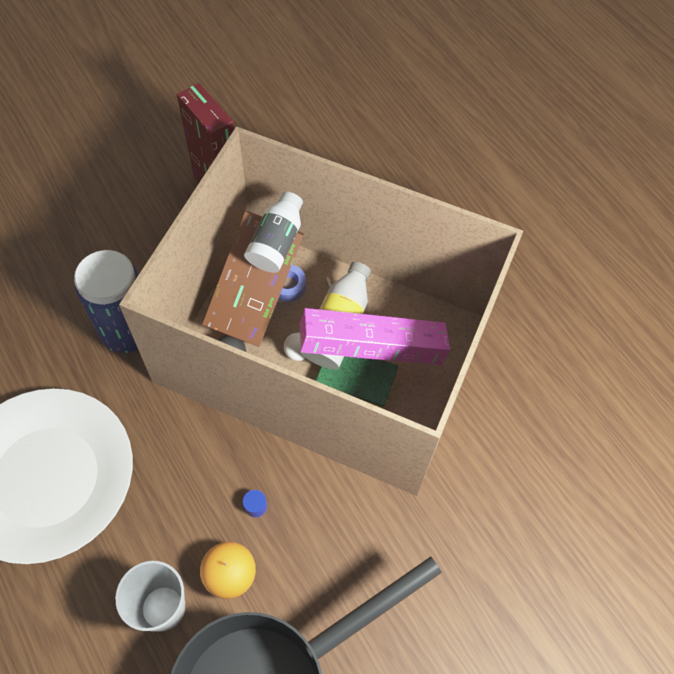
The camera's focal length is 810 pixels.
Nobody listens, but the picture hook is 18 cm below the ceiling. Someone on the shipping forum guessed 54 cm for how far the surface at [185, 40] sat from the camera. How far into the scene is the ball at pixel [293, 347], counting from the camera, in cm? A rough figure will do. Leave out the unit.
113
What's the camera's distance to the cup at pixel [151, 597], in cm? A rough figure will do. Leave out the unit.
100
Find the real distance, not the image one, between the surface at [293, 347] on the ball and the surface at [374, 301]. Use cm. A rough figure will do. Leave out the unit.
16
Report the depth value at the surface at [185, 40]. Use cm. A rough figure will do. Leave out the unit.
145
